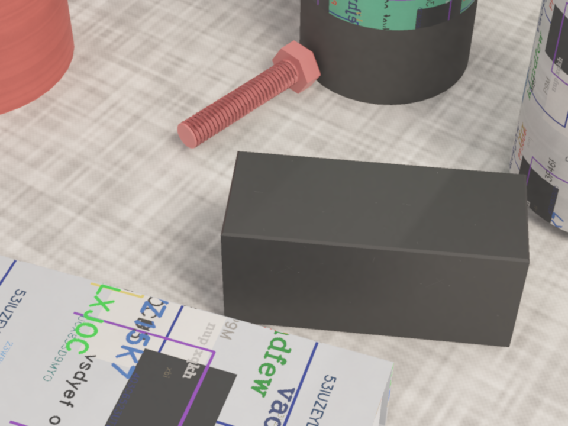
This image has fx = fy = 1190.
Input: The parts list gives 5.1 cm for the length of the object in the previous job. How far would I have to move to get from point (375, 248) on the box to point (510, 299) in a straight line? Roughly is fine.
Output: roughly 5 cm
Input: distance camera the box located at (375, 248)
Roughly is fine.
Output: roughly 39 cm
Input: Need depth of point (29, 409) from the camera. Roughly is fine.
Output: roughly 36 cm
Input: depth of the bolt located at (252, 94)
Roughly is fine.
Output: roughly 49 cm
